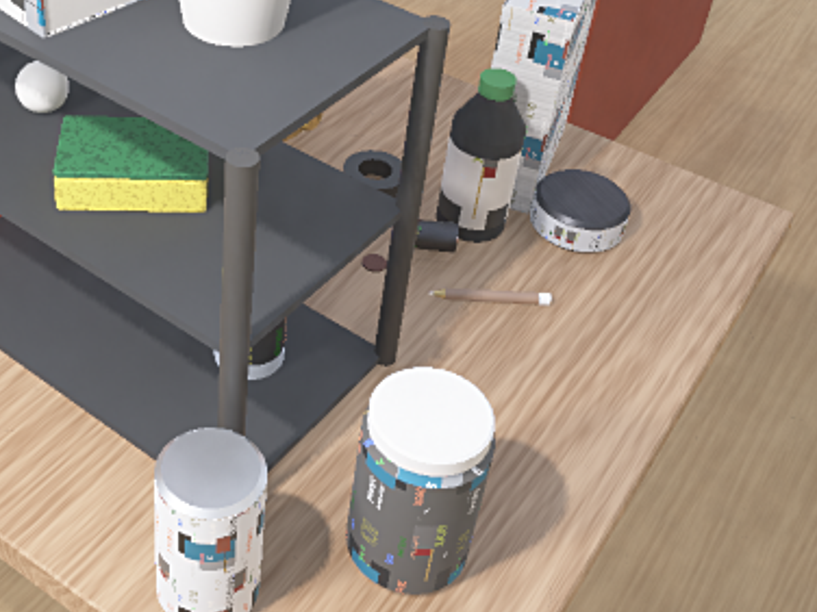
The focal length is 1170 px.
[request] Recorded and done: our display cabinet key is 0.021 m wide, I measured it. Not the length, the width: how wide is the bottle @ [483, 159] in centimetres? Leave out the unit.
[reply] 5.8
